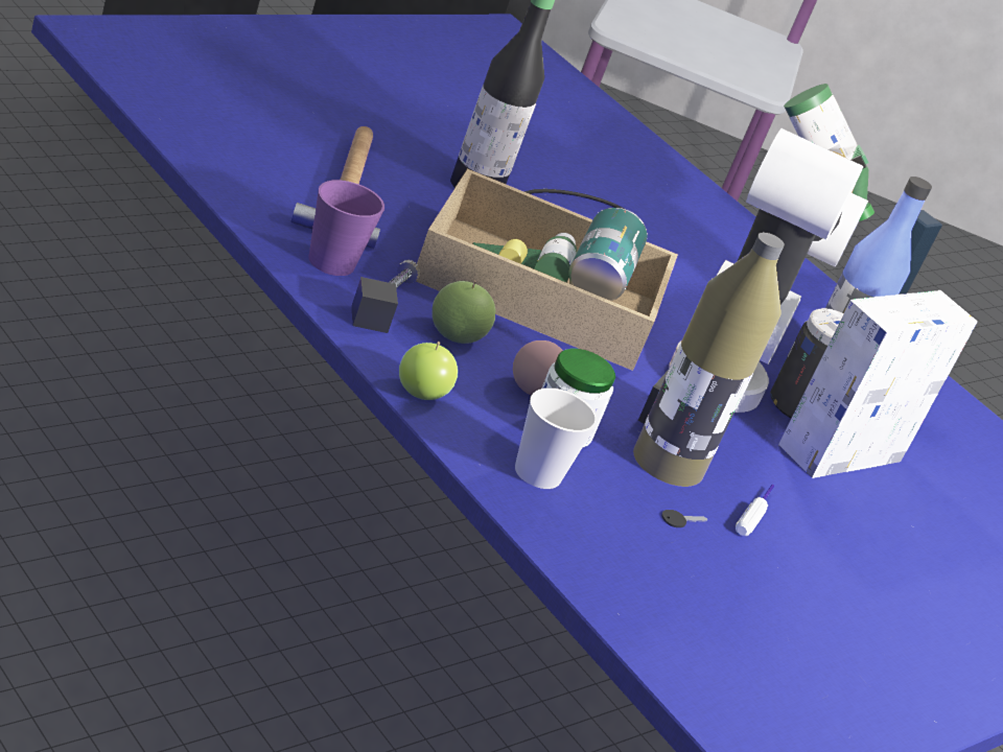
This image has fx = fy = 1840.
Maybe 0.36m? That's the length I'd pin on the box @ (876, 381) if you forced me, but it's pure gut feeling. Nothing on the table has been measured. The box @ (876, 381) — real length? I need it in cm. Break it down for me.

Distance from the camera ~ 222.0 cm
Endpoints: (824, 475), (924, 292)
Span in the image = sqrt((924 - 824)**2 + (475 - 292)**2) = 209 px
Physical span = distance from the camera * span in the image / focal length = 222.0 * 209 / 1840 = 25.2 cm
